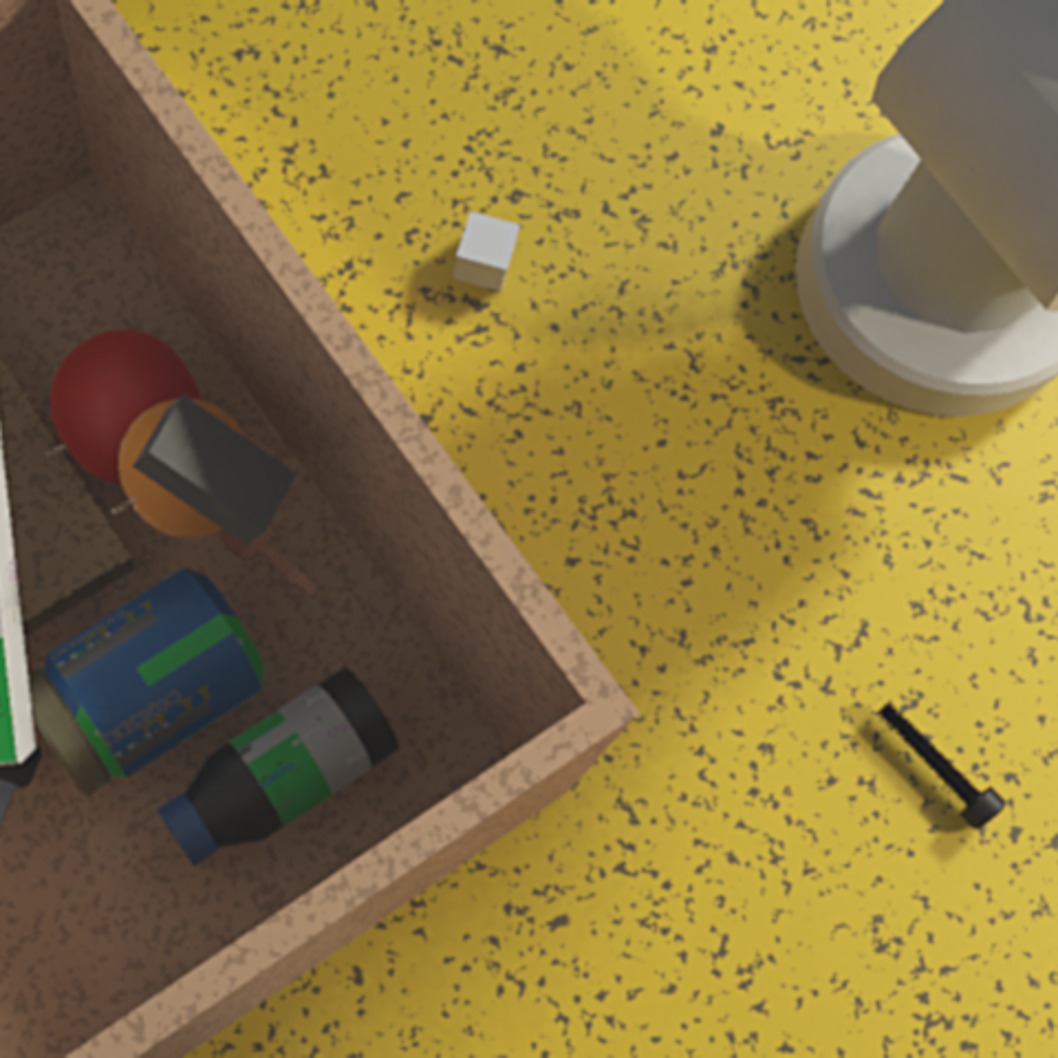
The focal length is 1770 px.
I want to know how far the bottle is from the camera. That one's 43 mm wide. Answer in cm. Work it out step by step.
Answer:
Physical size = 4.3 cm, as given
Endpoints: (248, 729), (303, 812)
Size in pixels = sqrt((303 - 248)^2 + (812 - 729)^2) = 100 px
Depth = focal length * physical size / size in pixels = 1770 * 4.3 / 100 = 76.1 cm
